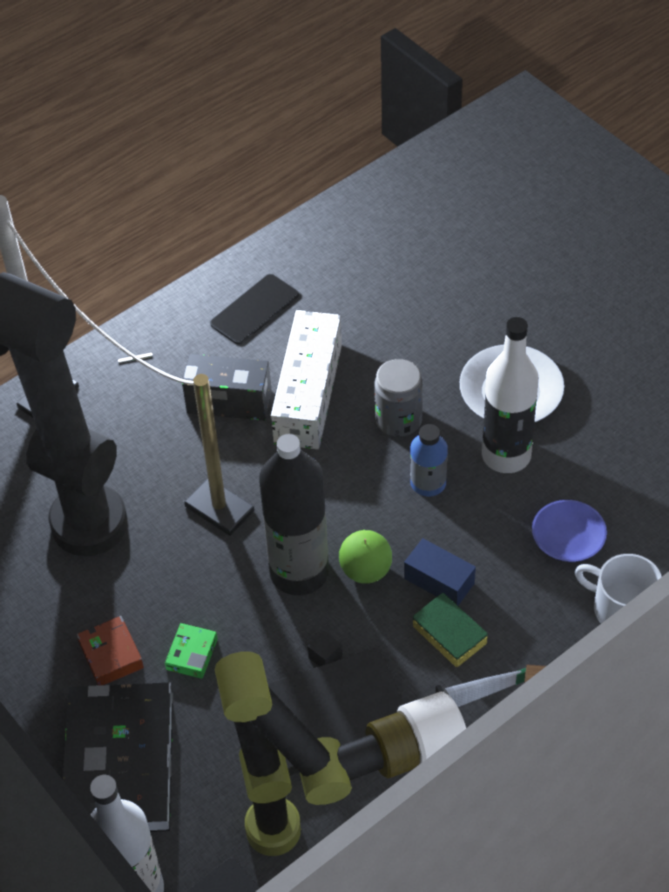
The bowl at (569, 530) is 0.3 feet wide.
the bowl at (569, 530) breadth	0.3 feet
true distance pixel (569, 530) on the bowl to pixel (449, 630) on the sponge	0.7 feet
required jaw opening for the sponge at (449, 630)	0.2 feet
